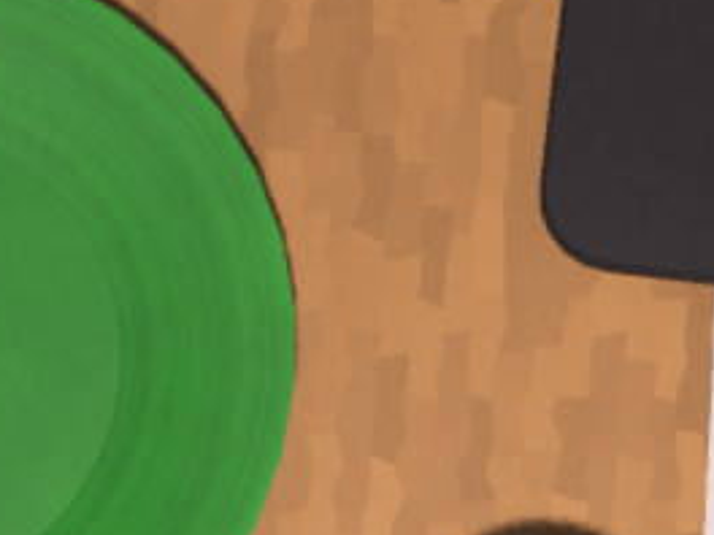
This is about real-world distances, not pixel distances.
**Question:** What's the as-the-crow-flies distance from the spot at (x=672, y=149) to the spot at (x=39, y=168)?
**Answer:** Estimated: 0.21 metres.

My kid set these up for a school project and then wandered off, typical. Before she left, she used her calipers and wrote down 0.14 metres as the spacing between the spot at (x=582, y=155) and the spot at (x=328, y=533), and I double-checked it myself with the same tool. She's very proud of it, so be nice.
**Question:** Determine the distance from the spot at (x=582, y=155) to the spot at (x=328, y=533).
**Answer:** 0.14 metres

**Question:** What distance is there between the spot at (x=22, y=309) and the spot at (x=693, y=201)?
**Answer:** 0.21 metres

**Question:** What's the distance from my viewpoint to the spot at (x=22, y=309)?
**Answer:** The depth is 1.2 metres.

